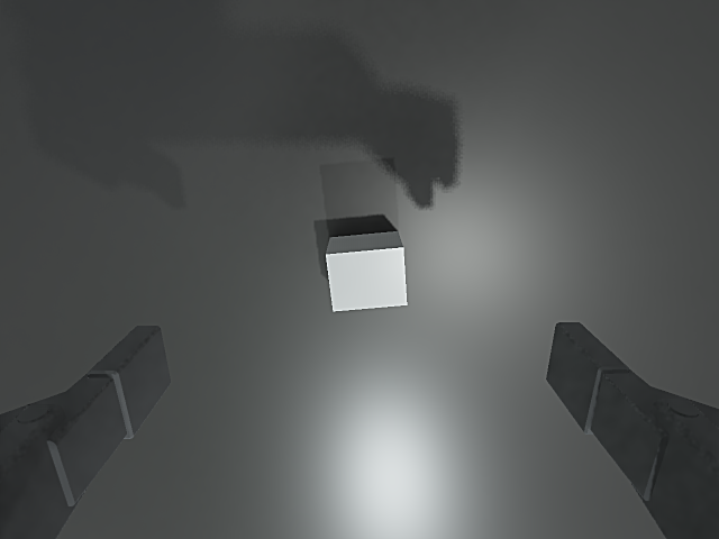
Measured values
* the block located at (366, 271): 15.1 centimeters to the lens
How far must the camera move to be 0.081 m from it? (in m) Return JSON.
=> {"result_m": 0.07}
